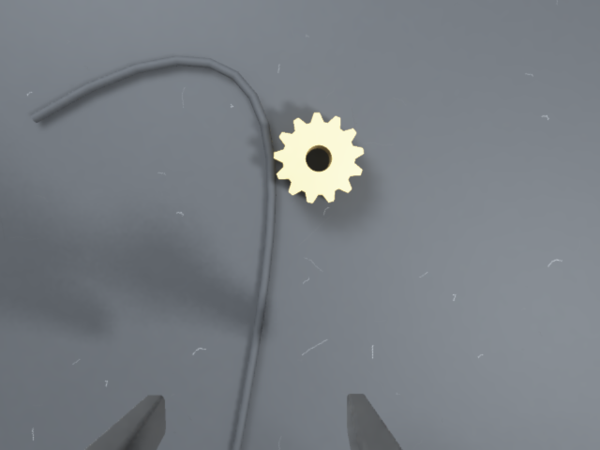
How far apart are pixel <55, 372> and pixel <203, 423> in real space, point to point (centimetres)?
7.9 centimetres
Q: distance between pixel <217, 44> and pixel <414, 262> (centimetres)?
14 centimetres
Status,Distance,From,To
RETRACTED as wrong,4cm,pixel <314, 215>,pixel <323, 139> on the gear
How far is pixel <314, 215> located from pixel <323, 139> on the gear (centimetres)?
4.1 centimetres
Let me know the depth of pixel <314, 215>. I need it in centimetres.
22.9 centimetres
